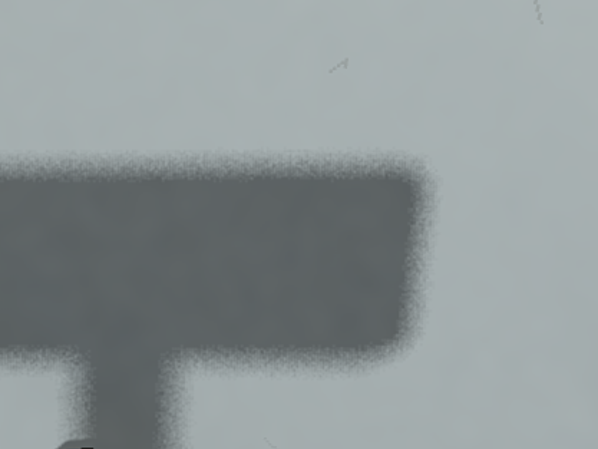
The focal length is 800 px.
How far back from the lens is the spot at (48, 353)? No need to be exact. 13 cm
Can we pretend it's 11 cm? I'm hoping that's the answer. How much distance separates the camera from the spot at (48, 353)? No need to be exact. 13 cm
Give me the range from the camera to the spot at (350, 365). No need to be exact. 13 cm
